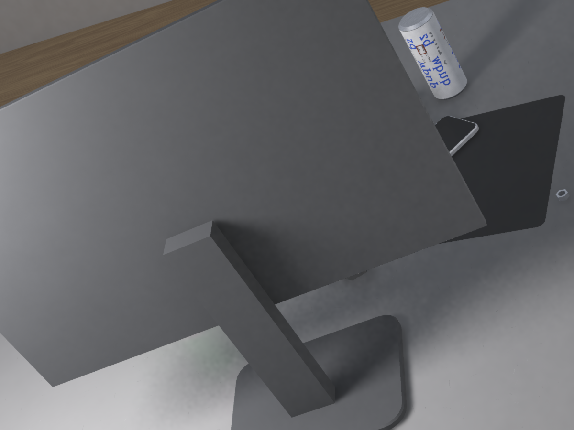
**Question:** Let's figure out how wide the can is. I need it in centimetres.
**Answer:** approx. 5 centimetres

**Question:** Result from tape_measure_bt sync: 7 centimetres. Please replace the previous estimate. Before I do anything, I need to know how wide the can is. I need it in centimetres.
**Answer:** 7 centimetres

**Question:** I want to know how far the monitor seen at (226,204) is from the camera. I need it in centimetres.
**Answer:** approx. 138 centimetres

